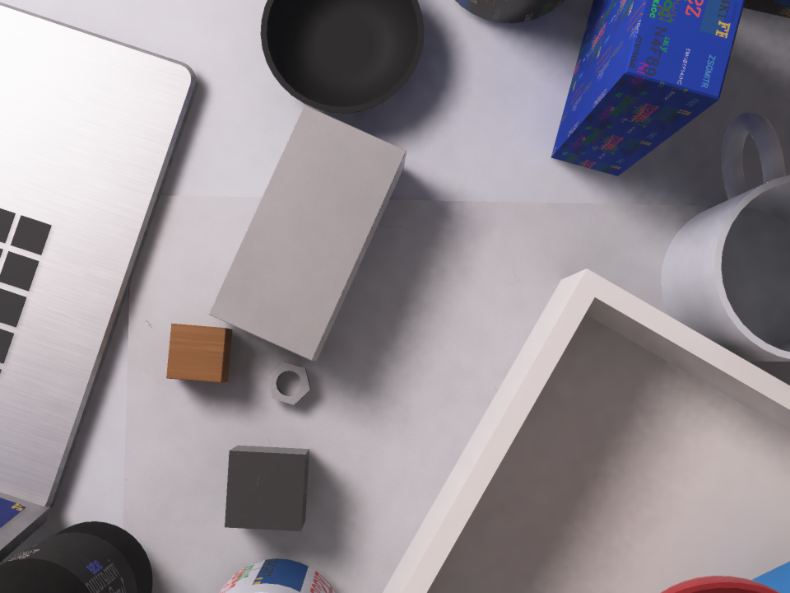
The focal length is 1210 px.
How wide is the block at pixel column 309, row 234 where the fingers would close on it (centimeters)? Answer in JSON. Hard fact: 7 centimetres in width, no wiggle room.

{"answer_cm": 7}

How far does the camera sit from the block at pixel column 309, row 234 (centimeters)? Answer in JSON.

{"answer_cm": 73}

